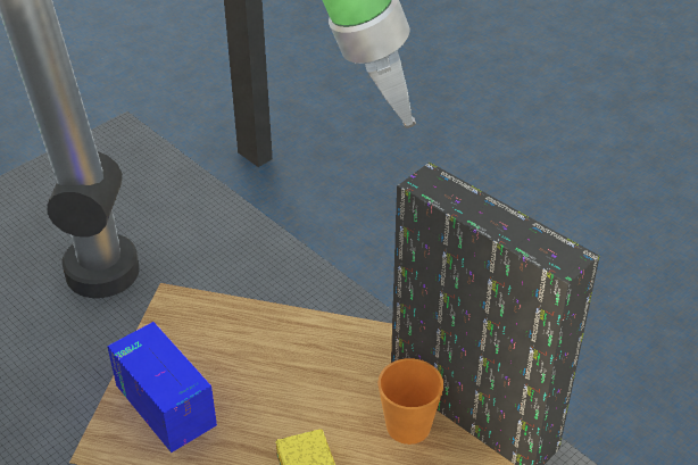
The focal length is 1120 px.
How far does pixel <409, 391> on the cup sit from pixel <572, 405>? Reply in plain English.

Straight line: 1.175 m.

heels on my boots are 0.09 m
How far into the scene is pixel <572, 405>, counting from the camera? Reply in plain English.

Approximately 2.422 m.

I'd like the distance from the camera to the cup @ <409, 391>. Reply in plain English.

The cup @ <409, 391> sits about 1.335 m away.

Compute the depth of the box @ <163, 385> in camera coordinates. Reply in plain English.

1.285 m.

